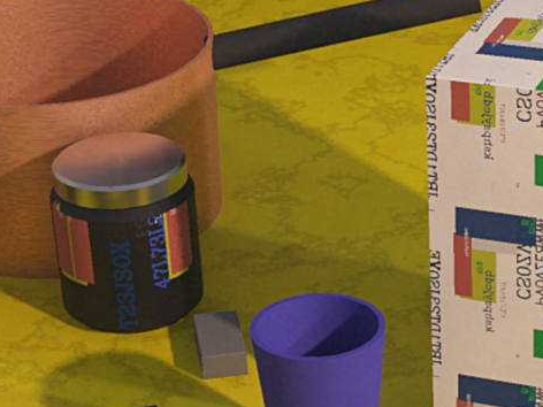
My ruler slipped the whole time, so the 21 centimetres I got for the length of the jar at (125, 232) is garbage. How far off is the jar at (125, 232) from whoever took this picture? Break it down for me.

Real size: about 11.8 cm
Opposite edges: (115, 134), (137, 333)
Apparent size = sqrt((137 - 115)^2 + (333 - 134)^2) = 200 px
Focal length: about 2100 px
Distance = focal length * real size / apparent size = 2100 * 11.8 / 200 = 123.9 cm
